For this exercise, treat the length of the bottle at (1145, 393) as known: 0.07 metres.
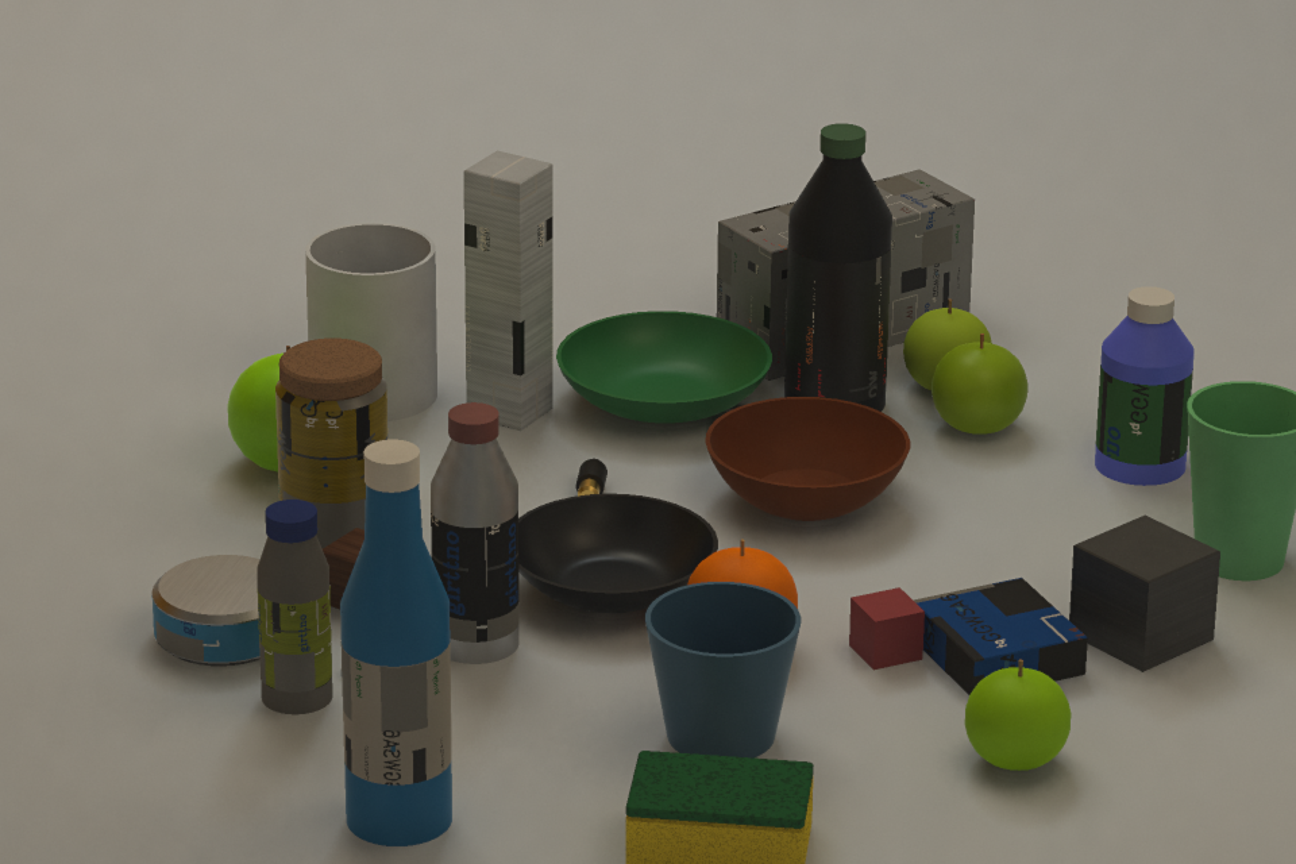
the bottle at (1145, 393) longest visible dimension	0.07 metres
